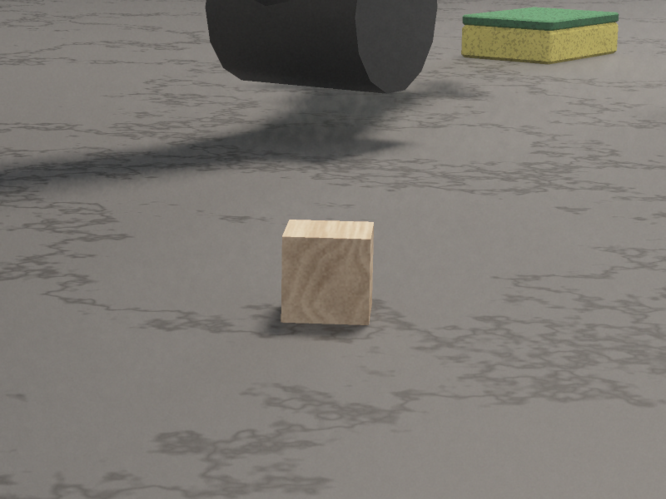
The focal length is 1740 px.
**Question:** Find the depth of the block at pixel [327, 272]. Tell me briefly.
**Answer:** The depth is 42.7cm.

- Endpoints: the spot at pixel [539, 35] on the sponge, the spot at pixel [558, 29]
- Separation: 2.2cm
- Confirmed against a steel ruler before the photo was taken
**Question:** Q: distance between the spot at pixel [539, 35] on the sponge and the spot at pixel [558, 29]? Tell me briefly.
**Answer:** I get 2.2cm.

